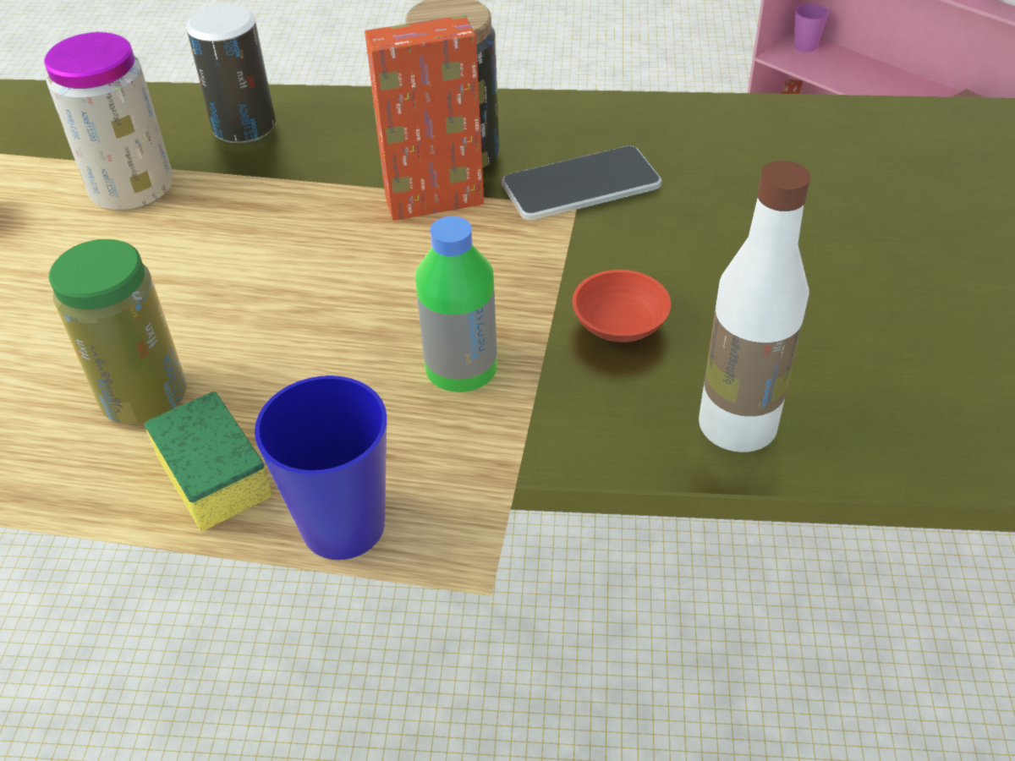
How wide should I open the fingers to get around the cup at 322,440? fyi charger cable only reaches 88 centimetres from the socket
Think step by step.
Depth: about 70.3 cm
Endpoints: (267, 466), (385, 468)
Apparent size = sqrt((385 - 267)^2 + (468 - 466)^2) = 118 px
Focal length: about 1100 px
Real size = depth * apparent size / focal length = 70.3 * 118 / 1100 = 7.5 cm
